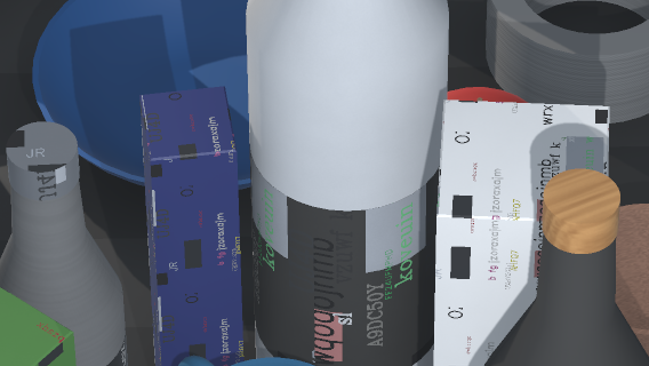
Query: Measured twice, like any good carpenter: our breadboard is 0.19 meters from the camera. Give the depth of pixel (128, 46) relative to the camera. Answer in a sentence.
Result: In camera coordinates, pixel (128, 46) has a depth of 2.01 meters.
